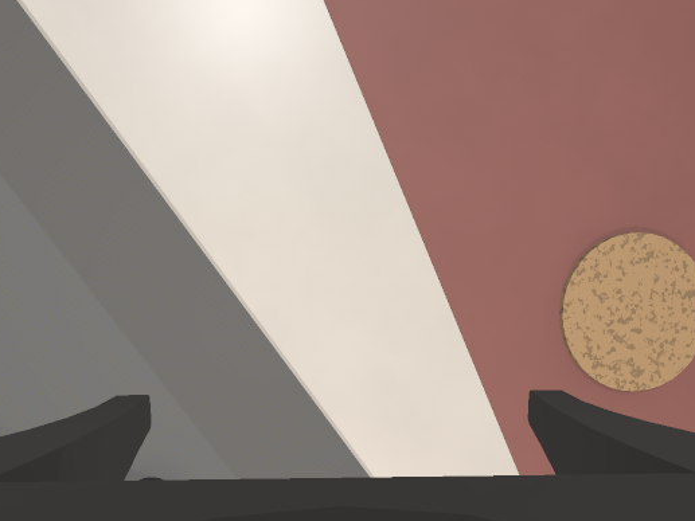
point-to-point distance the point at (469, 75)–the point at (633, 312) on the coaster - 6.3 inches
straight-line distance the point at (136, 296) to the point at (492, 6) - 32 inches
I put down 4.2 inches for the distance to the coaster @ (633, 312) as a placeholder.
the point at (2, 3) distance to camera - 38.3 inches
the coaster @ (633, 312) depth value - 14 inches
